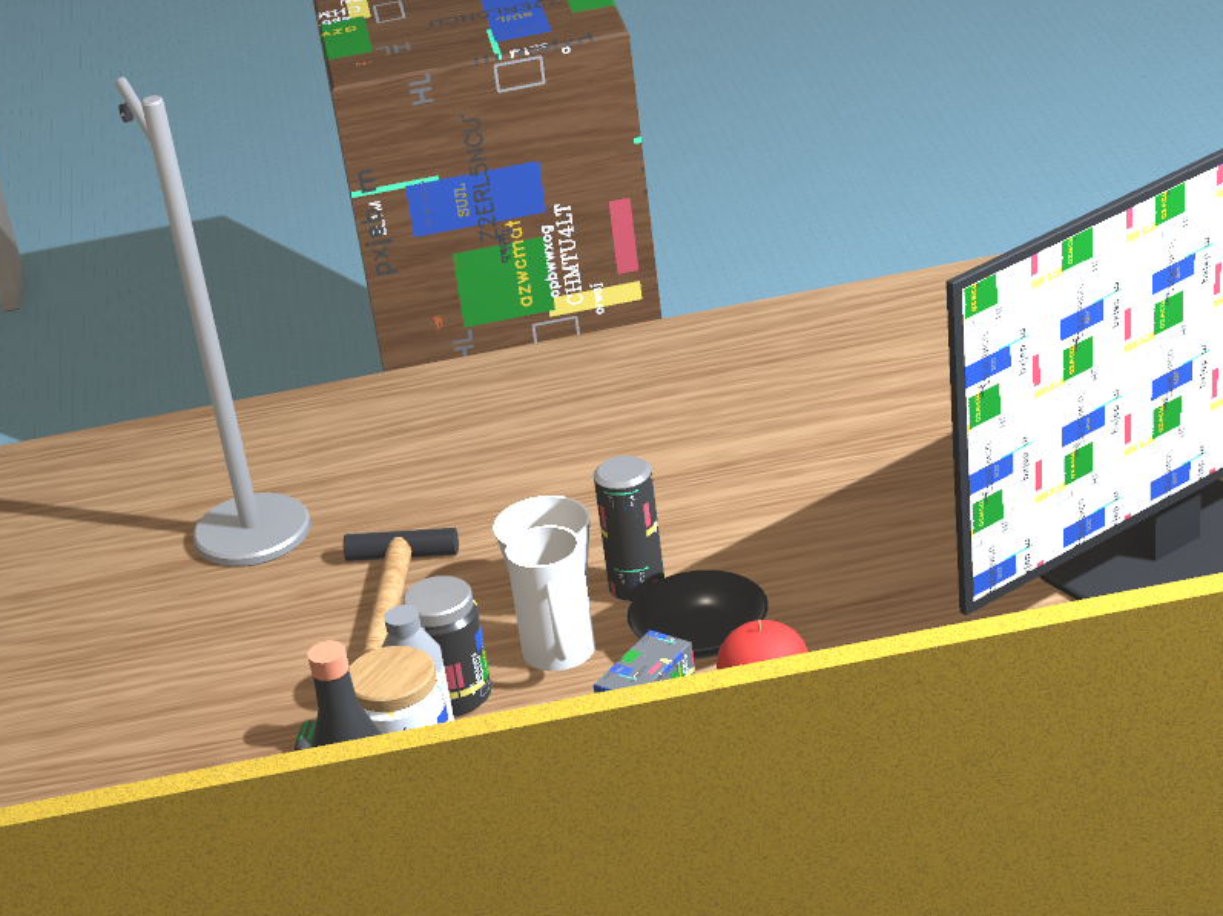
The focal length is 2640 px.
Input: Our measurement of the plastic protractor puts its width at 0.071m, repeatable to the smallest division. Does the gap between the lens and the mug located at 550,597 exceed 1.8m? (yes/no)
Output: yes
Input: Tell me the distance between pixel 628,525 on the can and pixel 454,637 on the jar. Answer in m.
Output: roughly 0.2m
